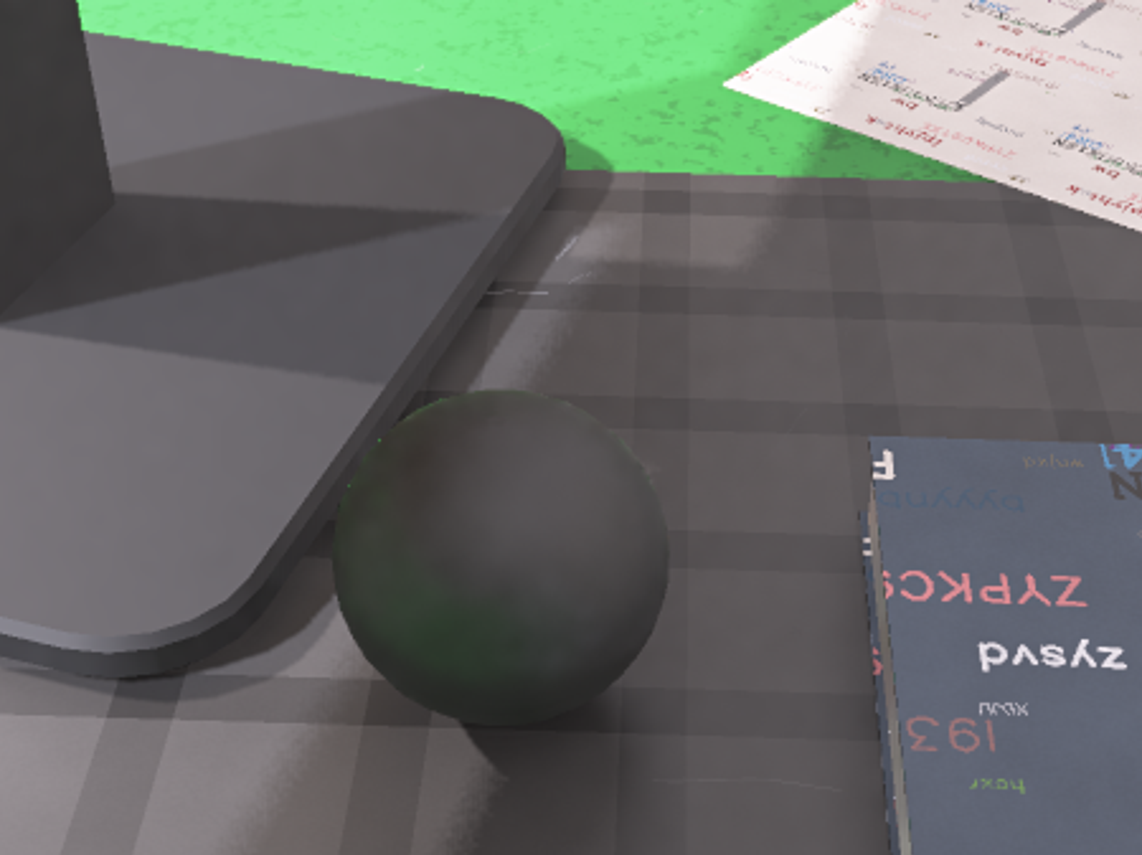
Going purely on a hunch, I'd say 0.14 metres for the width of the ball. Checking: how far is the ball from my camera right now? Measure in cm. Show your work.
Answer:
Actual span: about 5.4 cm
Edges: (333, 556), (668, 556)
Apparent span = 668 - 333 = 335 px
Focal length: about 1870 px
Distance from the camera = focal length * actual span / apparent span = 1870 * 5.4 / 335 = 30.1 cm
